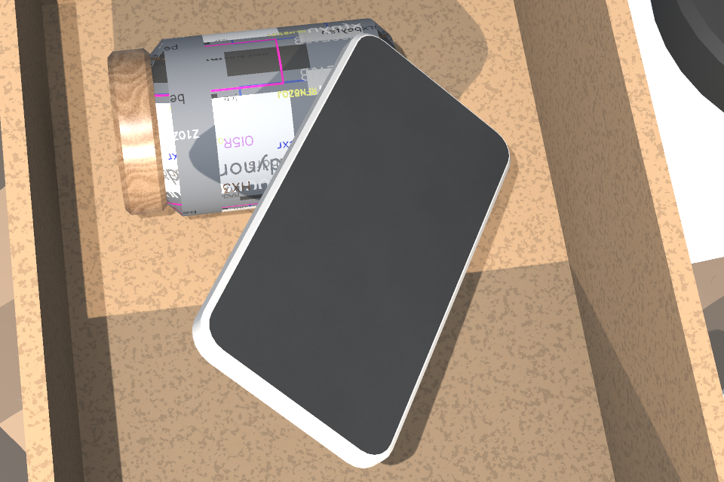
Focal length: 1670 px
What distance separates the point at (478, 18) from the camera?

around 26.2 in

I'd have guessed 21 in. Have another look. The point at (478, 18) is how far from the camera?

around 26.2 in

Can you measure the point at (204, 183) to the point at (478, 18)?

around 5.8 in

